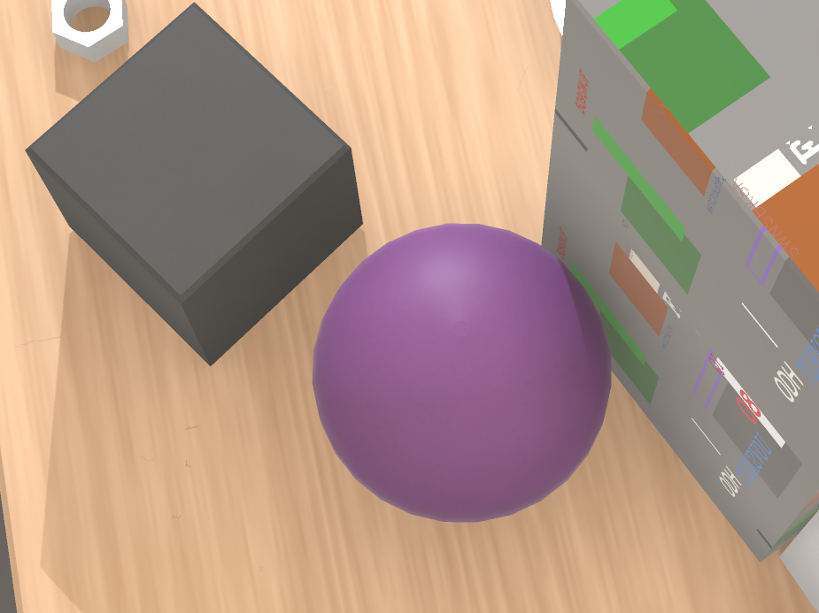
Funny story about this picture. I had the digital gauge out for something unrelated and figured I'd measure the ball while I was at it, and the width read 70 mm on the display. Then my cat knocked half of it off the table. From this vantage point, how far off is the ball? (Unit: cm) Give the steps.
Physical size ≈ 7.0 cm (as stated)
Endpoints: (312, 372), (610, 372)
Size in the image = 610 - 312 = 298 px
Focal length ≈ 1910 px
Distance from the camera = focal length · physical size / size in the image = 1910 · 7.0 / 298 = 44.9 cm
